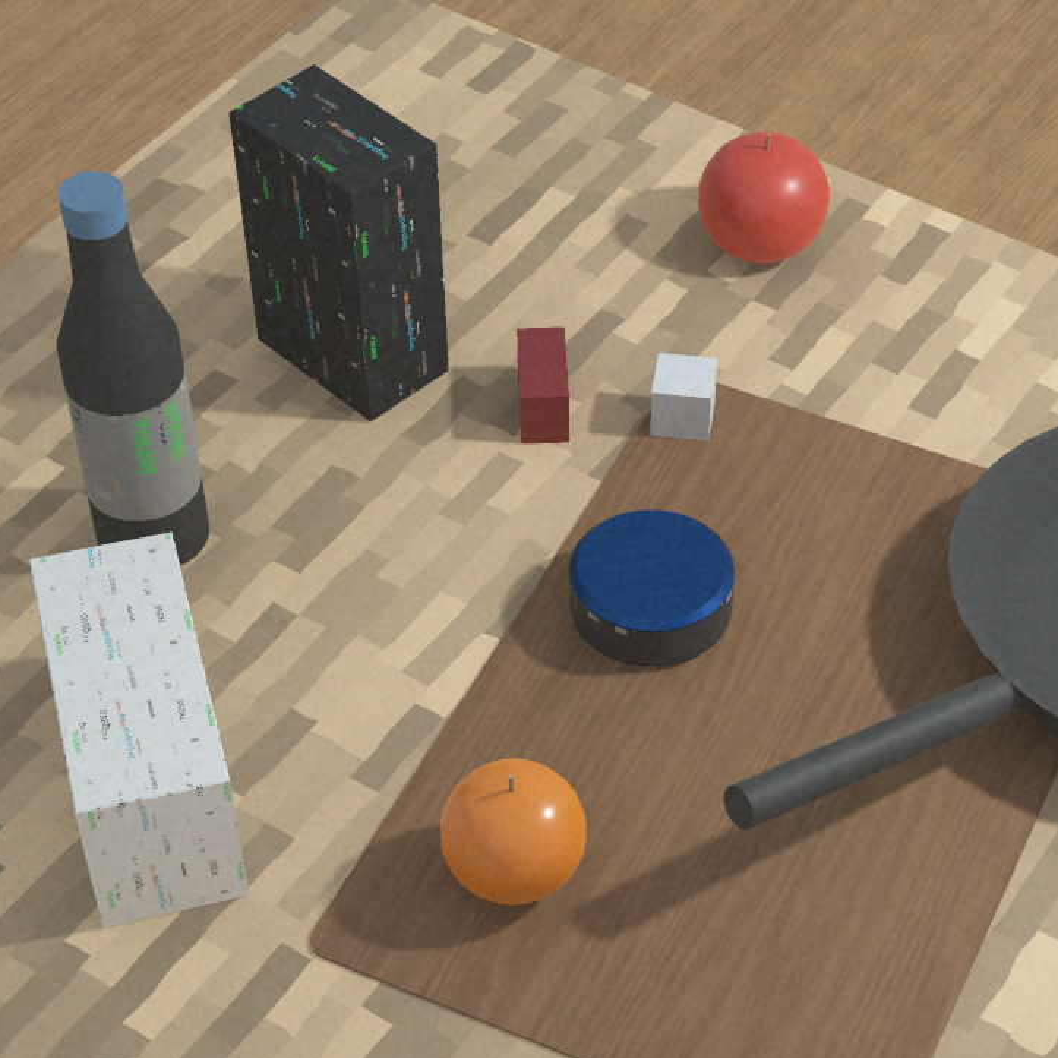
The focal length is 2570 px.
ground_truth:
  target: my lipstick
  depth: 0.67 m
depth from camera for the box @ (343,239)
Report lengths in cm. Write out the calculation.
Physical size ≈ 19.0 cm
Edge pixels: (325, 72), (370, 420)
Size in pixels = √((370 - 325)² + (420 - 72)²) = 351 px
Distance from the camera = focal length × physical size / size in pixels = 2570 × 19.0 / 351 = 139.1 cm
